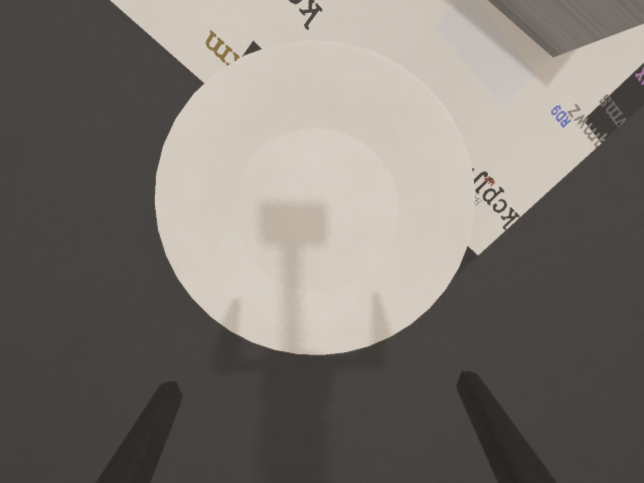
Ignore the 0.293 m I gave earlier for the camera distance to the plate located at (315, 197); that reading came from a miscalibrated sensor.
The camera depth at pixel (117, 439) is 0.299 m.
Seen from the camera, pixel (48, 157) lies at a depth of 0.214 m.
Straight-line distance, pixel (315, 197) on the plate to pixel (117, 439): 0.317 m.
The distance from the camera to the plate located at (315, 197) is 0.219 m.
